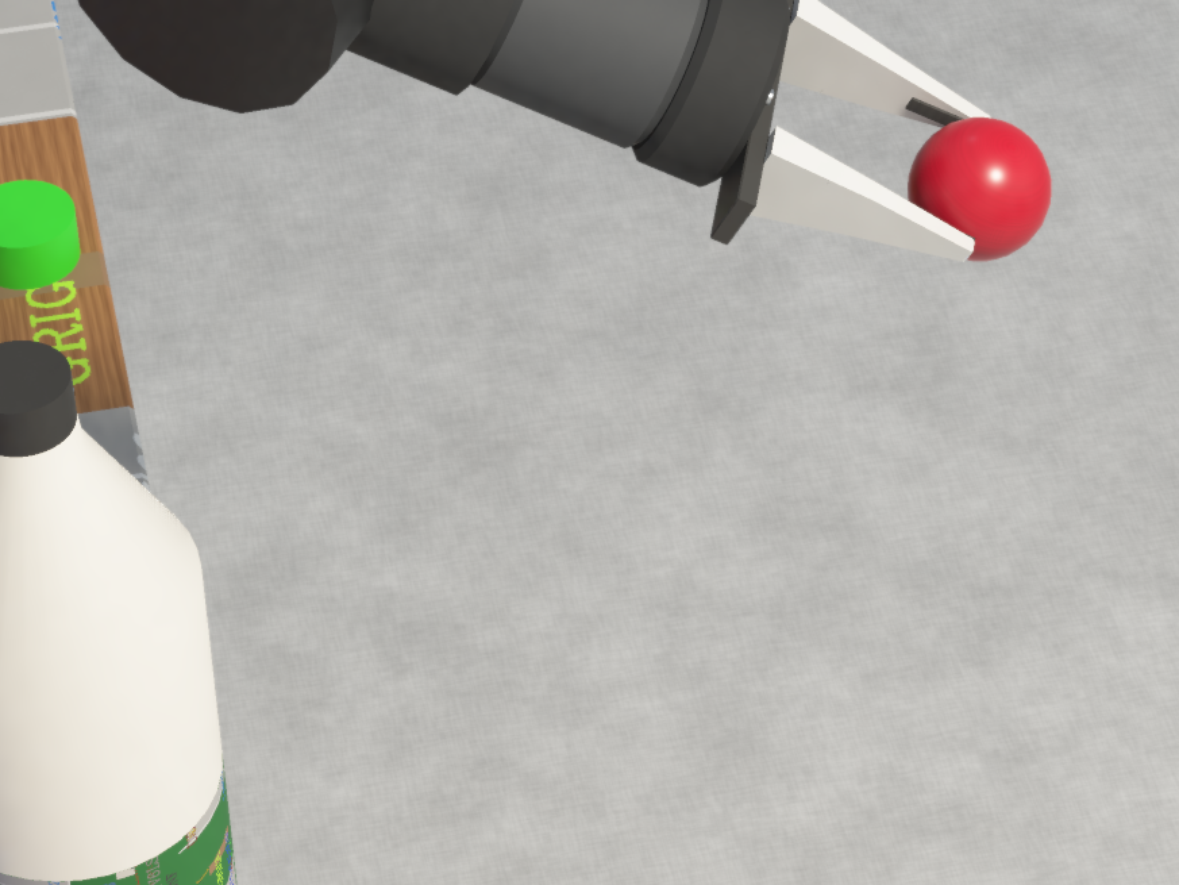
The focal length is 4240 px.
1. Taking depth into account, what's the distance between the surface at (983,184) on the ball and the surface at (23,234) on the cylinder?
about 53.2 centimetres
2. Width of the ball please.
about 4.1 centimetres
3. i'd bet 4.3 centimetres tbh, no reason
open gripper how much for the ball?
about 4.1 centimetres
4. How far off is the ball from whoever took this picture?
about 123.9 centimetres
